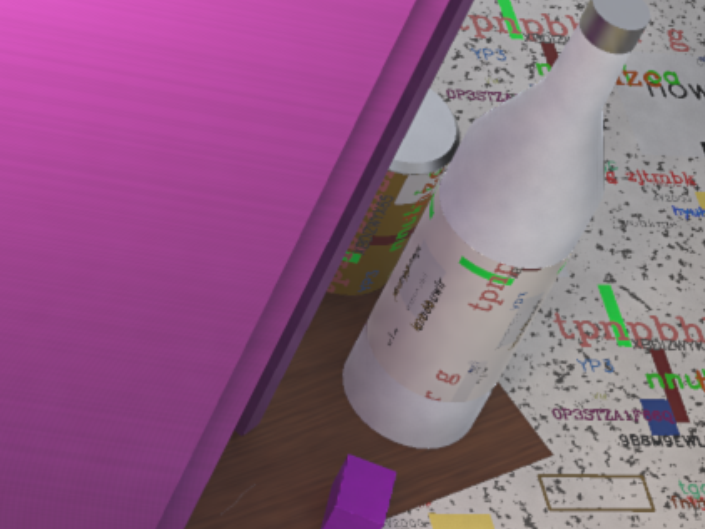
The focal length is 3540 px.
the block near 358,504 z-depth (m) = 1.8
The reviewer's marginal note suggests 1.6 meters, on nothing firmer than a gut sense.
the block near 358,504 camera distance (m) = 1.8
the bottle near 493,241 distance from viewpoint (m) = 1.76
